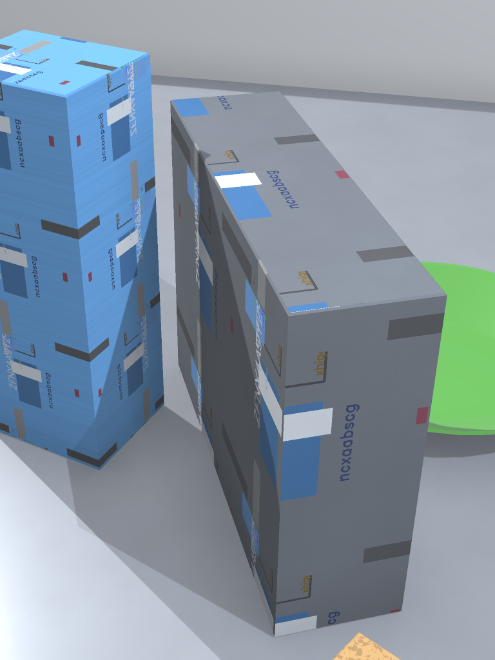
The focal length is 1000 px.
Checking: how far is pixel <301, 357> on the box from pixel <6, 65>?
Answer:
197 millimeters
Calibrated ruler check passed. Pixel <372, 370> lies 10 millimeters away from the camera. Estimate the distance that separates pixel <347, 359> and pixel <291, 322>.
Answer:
29 millimeters
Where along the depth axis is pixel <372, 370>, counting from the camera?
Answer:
About 364 millimeters, going by the photo. Is 10 millimeters a typo?
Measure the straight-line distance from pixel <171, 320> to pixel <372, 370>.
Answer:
294 millimeters
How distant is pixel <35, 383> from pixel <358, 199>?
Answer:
198 millimeters
